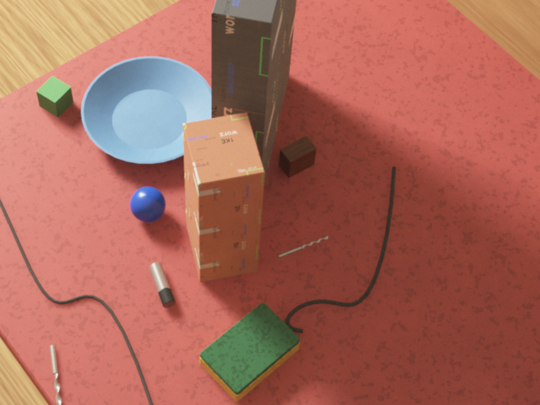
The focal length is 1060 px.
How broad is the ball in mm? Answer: Close to 39 mm.
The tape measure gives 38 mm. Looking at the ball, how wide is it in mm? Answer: The answer is 38 mm.
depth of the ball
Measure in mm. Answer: 1135 mm.
